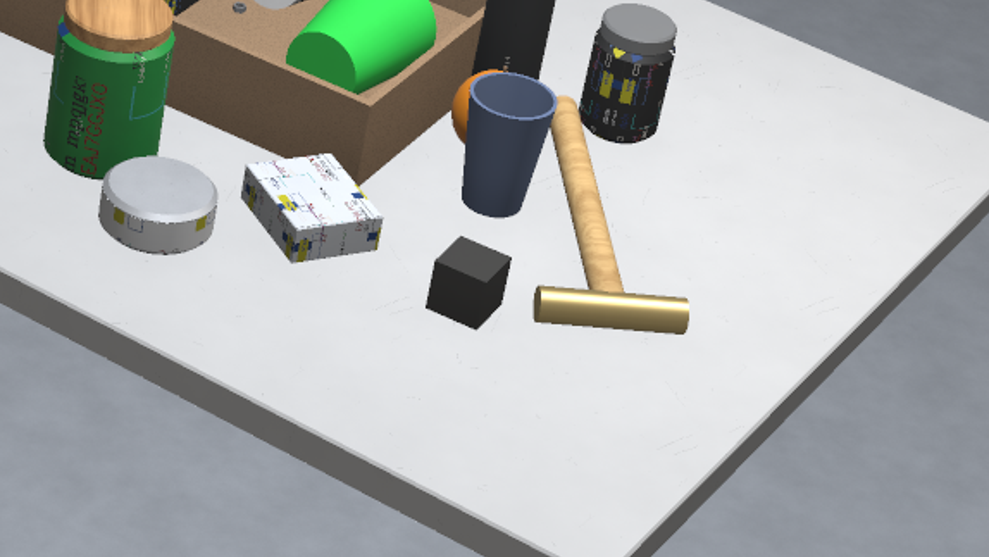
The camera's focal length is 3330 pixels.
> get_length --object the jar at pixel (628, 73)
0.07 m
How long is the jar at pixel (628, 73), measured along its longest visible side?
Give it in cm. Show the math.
Real span = 7.0 cm (your figure)
So the length is 7.0 cm.
